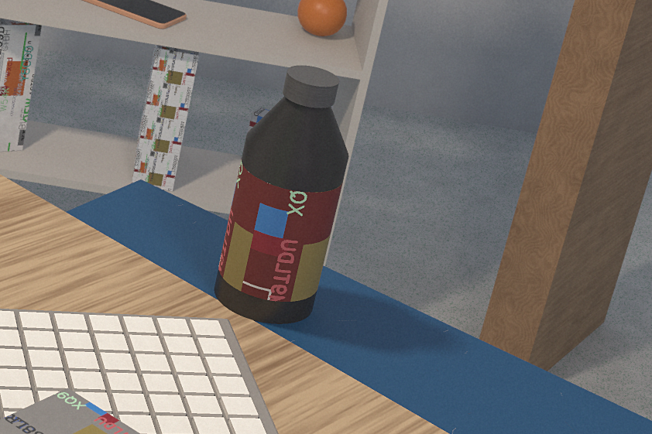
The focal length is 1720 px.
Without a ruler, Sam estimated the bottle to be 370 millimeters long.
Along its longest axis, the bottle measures 150 millimeters.
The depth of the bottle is 964 millimeters.
